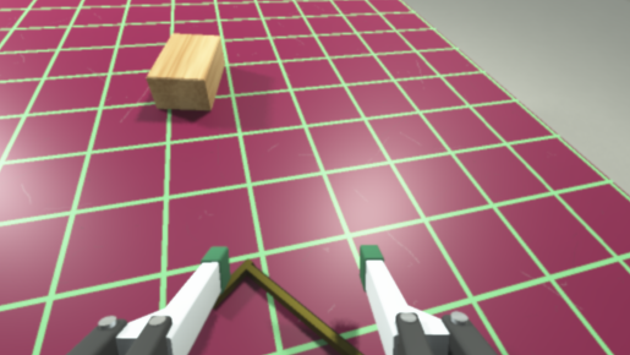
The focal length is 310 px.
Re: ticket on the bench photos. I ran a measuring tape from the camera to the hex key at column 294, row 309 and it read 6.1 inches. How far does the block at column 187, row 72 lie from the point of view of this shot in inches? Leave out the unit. 9.6
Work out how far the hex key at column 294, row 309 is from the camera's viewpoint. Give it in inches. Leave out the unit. 6.1
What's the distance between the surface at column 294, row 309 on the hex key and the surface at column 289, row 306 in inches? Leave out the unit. 0.1
